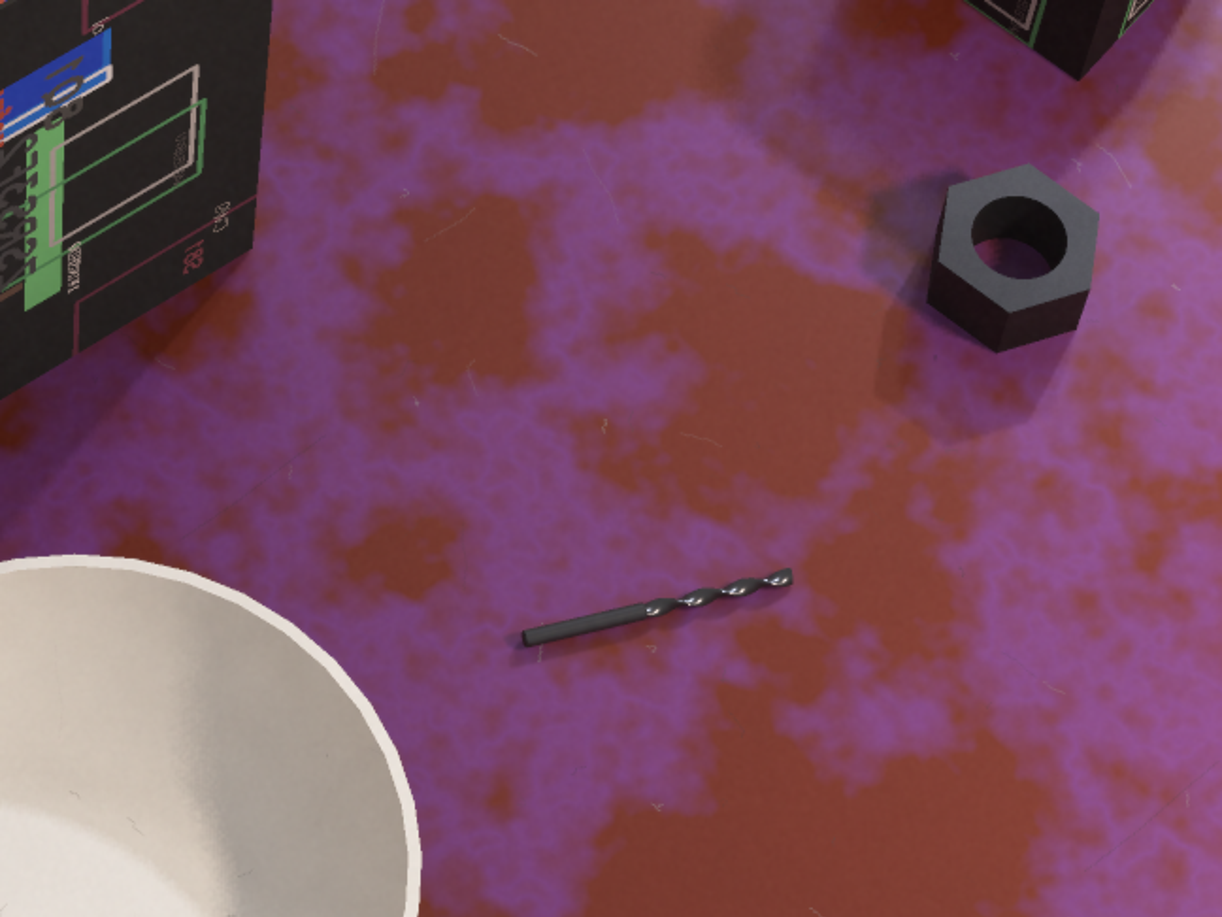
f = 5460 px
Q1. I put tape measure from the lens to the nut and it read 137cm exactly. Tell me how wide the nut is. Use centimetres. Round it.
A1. 4cm

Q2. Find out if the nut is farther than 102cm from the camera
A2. yes

